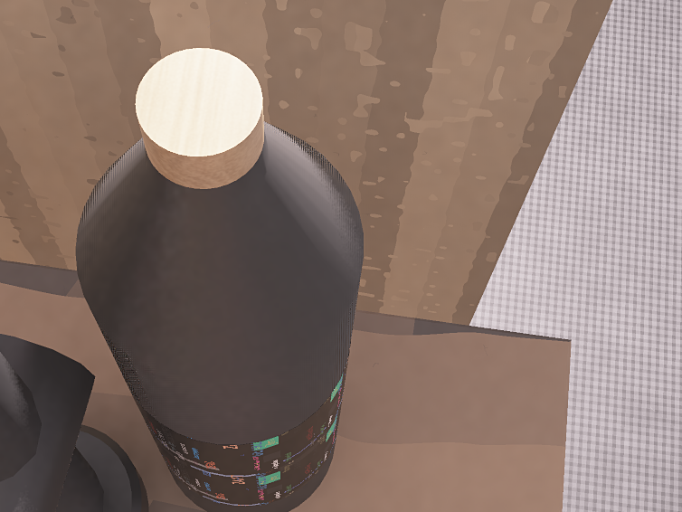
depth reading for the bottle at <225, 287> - 11.1 inches.
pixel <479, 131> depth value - 30.9 inches.
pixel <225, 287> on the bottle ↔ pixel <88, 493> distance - 8 inches.
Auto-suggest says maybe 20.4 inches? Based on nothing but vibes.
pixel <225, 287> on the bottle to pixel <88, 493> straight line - 8 inches.
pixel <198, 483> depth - 17.7 inches.
